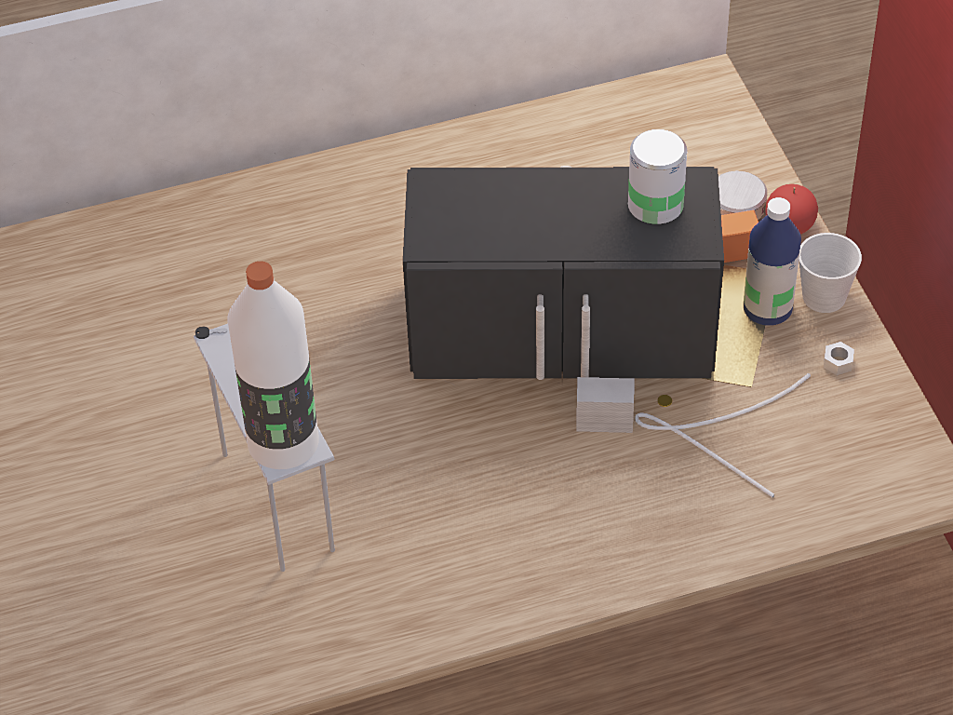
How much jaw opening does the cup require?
Approx. 8 centimetres.
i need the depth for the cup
Approx. 327 centimetres.
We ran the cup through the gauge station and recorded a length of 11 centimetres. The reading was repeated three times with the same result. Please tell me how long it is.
11 centimetres.
